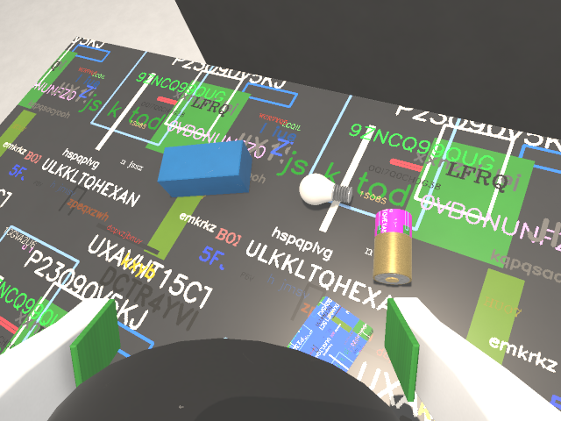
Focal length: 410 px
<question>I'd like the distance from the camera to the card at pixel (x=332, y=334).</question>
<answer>approximately 36.2 centimetres</answer>
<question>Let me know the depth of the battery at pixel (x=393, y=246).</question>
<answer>approximately 35.3 centimetres</answer>
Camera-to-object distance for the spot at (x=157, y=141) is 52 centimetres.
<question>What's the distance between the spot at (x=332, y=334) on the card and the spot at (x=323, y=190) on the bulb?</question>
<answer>approximately 13.5 centimetres</answer>
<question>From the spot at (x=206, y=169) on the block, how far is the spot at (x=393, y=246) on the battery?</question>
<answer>approximately 20.7 centimetres</answer>
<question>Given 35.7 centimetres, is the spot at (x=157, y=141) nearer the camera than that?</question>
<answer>no</answer>
